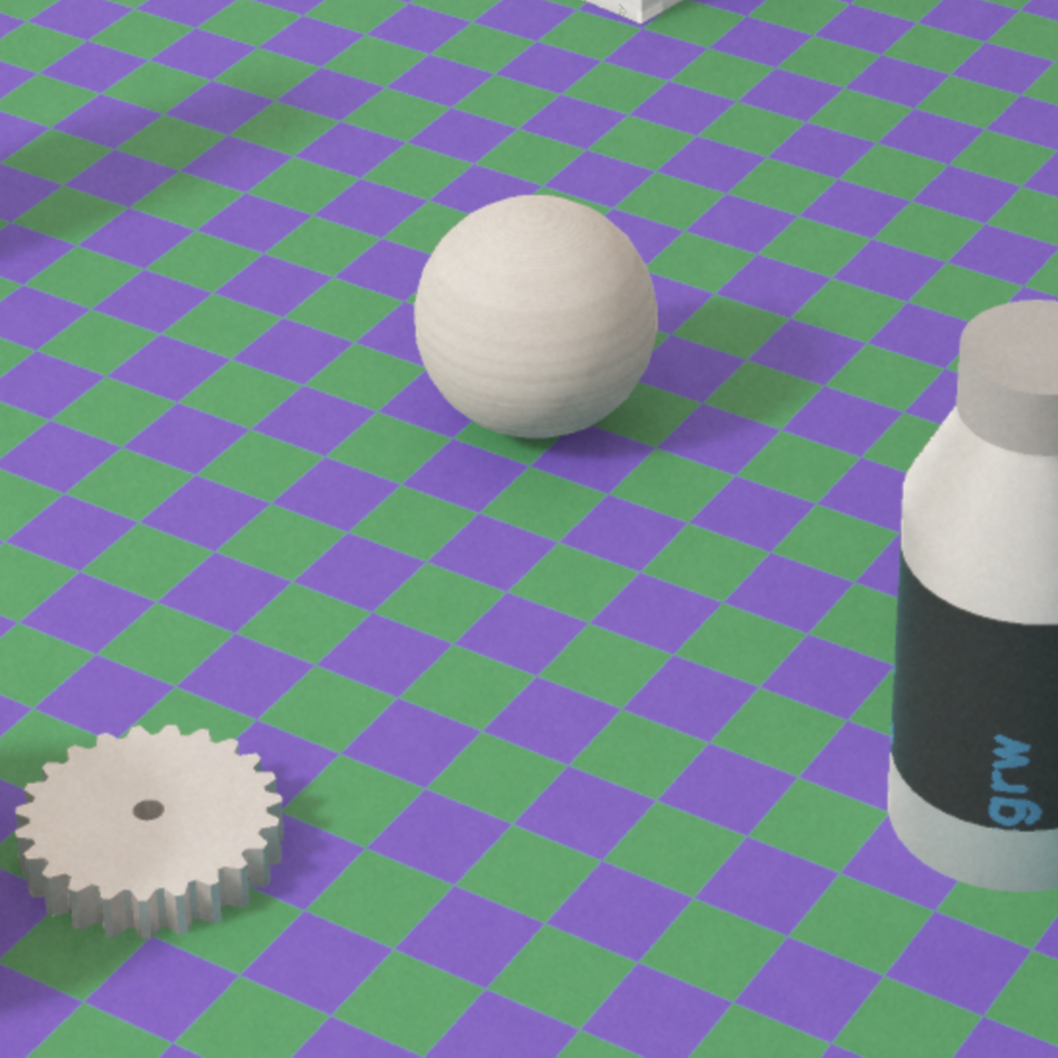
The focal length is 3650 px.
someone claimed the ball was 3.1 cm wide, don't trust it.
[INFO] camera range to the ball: 76.9 cm
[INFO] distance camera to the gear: 68.1 cm
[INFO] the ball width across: 5.1 cm
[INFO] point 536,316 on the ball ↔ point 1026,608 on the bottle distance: 16.3 cm
